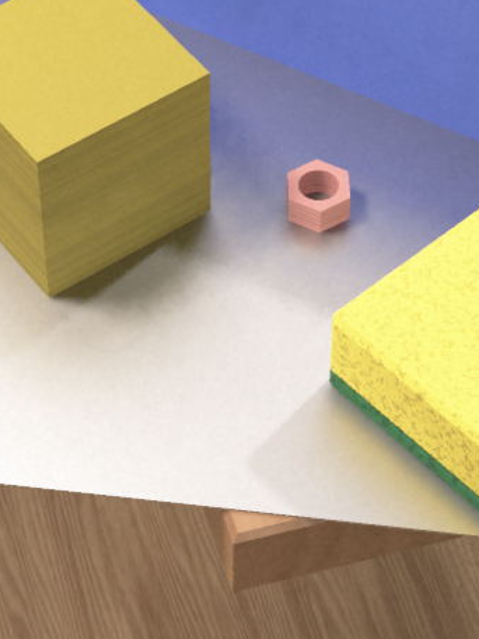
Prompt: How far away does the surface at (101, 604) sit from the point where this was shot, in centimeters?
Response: 151.9

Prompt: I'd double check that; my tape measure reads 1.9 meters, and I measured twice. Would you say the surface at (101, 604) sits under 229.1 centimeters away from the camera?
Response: yes

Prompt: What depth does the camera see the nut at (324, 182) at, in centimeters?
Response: 96.9

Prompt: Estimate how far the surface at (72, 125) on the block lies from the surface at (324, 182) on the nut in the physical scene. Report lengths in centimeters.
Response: 12.4

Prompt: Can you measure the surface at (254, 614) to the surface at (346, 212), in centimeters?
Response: 97.3

